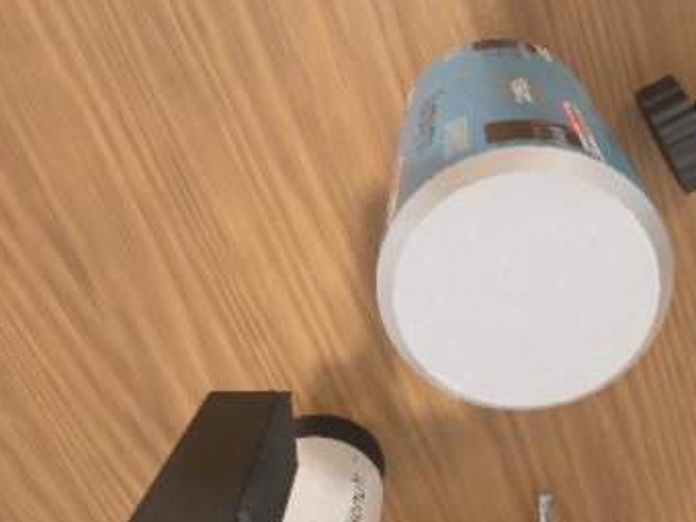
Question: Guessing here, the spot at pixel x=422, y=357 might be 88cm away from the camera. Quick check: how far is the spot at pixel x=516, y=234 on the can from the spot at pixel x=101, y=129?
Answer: 18.3cm

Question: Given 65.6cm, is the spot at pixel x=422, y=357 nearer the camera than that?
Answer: yes

